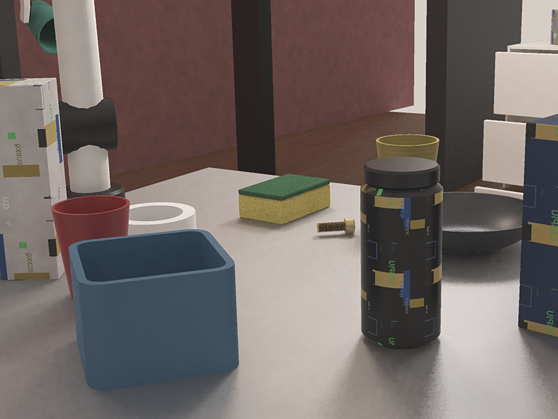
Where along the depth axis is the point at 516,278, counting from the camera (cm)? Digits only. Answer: 92.4
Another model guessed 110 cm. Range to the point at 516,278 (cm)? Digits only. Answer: 92.4
